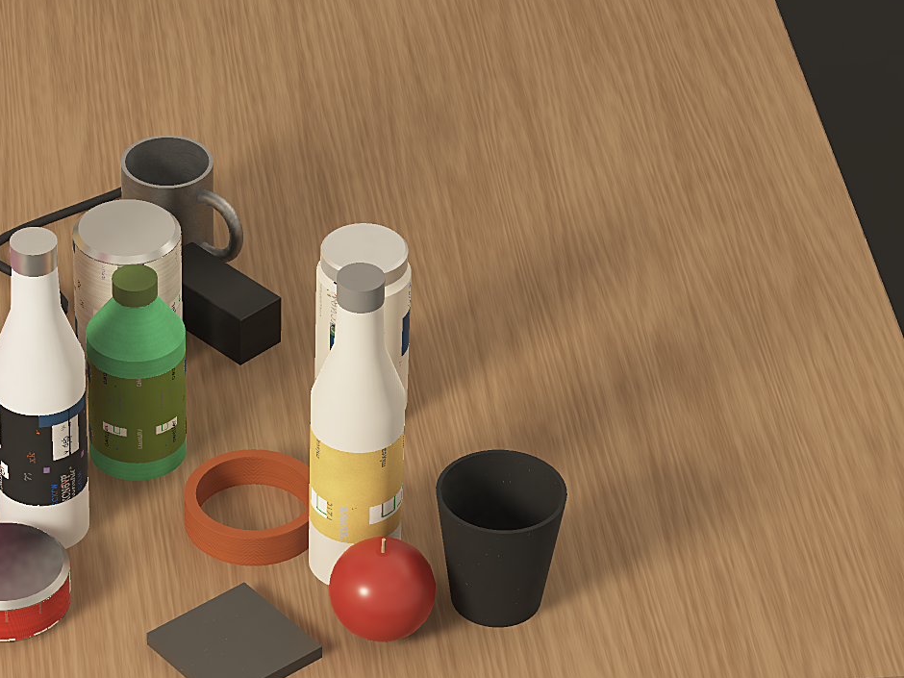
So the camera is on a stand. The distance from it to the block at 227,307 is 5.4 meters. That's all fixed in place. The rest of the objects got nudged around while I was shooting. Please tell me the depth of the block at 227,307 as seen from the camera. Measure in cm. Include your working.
Distance ≈ 540.0 cm, as given
No estimate is needed, so the answer is 540.0 cm.
